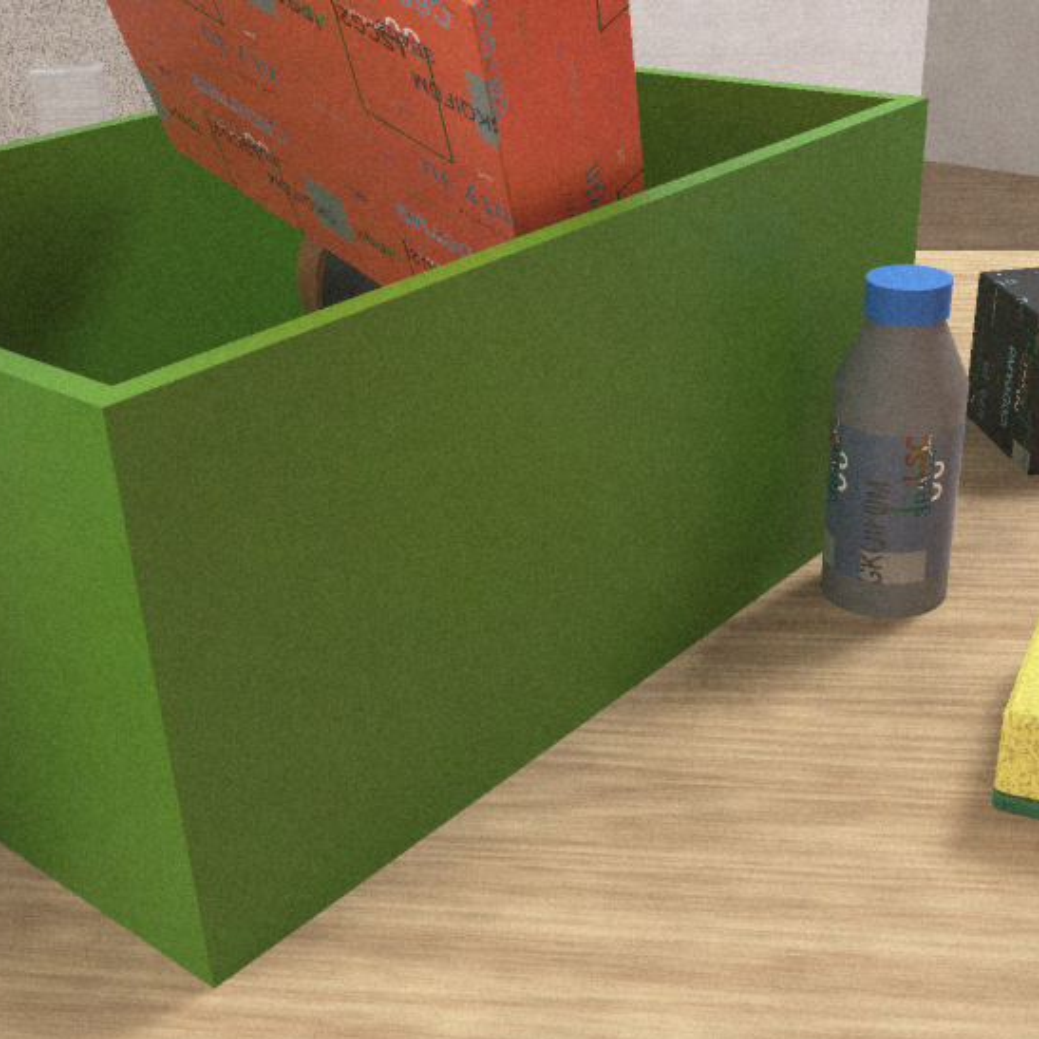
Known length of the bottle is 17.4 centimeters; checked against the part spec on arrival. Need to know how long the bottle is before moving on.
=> 17.4 centimeters
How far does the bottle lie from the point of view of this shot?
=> 72.1 centimeters
